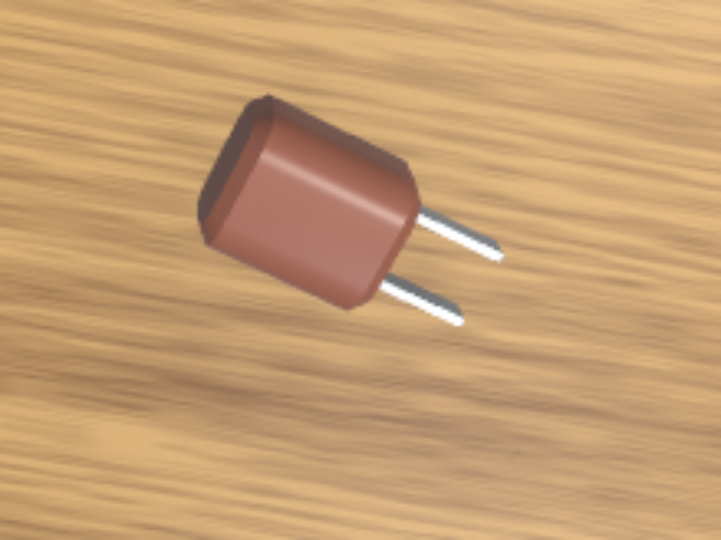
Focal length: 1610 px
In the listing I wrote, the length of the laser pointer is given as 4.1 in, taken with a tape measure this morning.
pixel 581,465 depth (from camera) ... 11.7 in
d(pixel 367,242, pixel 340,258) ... 0.2 in
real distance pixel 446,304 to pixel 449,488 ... 1.7 in
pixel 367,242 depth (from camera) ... 9.9 in
